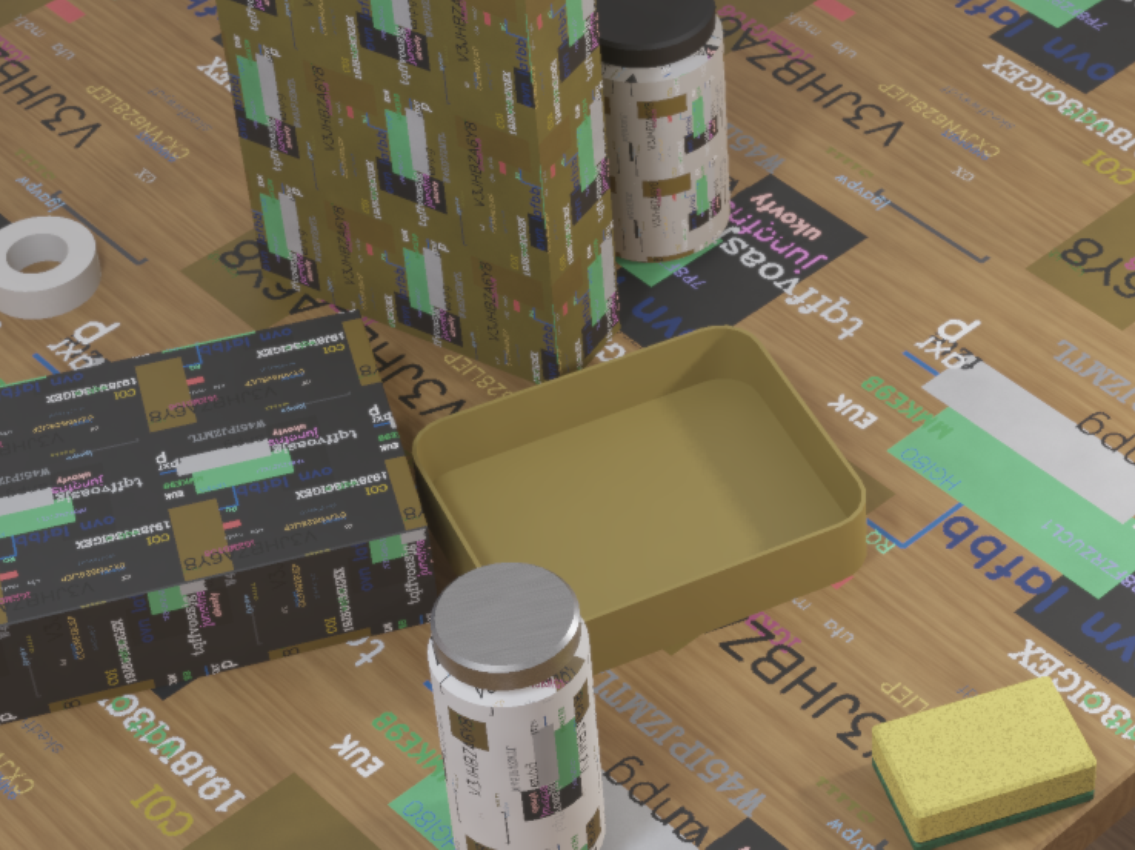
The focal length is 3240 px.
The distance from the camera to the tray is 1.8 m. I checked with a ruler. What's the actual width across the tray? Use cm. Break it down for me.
Depth = 180.0 cm (your figure)
Opposite edges: (454, 570), (824, 430)
Apparent size = √((824 - 454)² + (570 - 430)²) = 396 px
True size = depth × apparent size / focal length = 180.0 × 396 / 3240 = 22.0 cm
